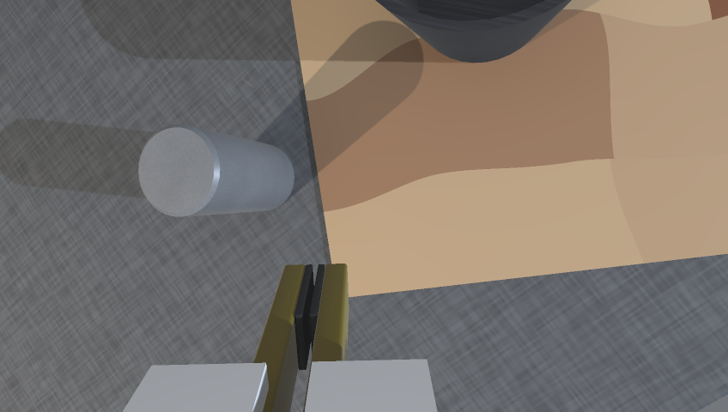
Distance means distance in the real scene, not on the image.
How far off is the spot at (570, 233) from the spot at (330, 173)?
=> 11.1 centimeters.
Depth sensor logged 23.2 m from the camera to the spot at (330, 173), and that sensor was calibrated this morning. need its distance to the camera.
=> It looks closer to 23.2 centimeters, so I'd double-check that 23.2 m.
